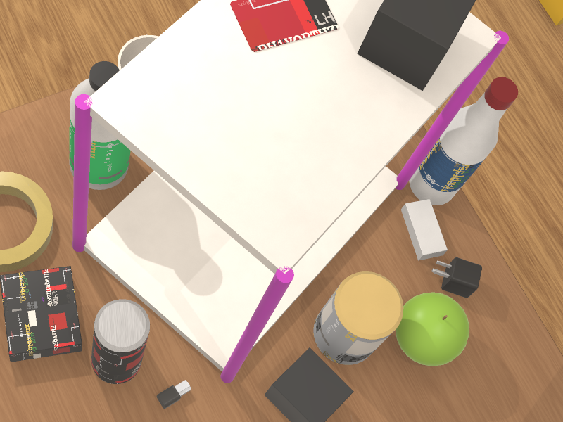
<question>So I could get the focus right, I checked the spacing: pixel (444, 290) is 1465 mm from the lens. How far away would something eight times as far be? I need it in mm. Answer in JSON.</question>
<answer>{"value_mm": 11720}</answer>
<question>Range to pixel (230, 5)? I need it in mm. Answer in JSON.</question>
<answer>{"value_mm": 1115}</answer>
